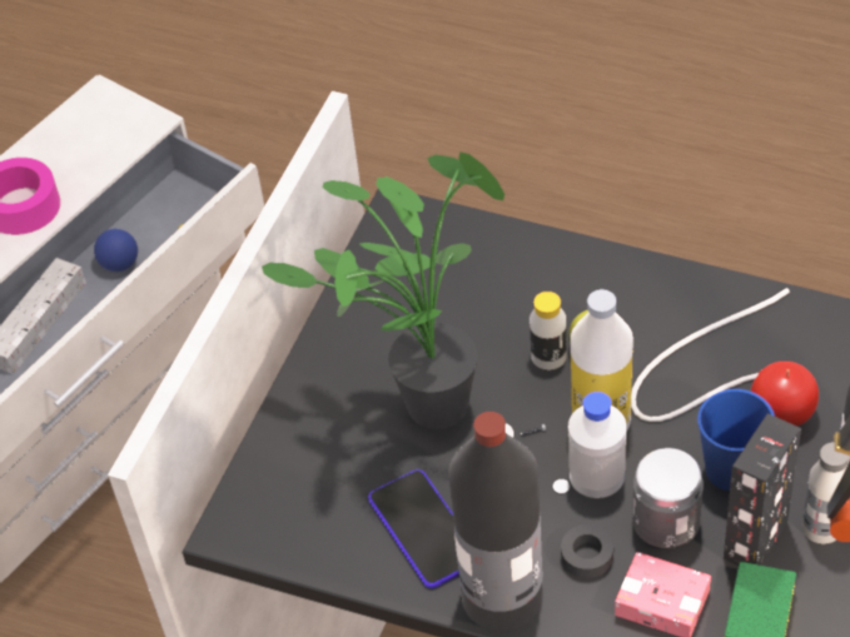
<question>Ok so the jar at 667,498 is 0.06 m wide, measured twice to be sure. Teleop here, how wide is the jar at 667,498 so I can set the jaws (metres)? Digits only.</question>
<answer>0.06</answer>
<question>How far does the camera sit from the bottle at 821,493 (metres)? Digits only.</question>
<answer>1.68</answer>
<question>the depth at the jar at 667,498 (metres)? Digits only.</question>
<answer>1.67</answer>
